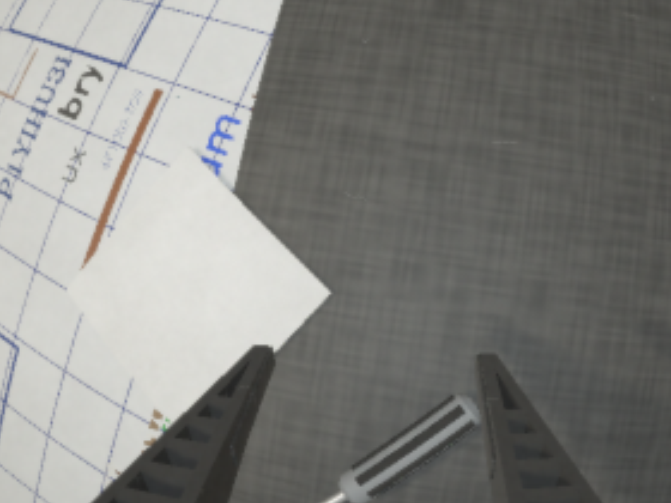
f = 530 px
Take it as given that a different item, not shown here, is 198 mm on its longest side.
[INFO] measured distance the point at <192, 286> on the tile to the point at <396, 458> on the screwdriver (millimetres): 128
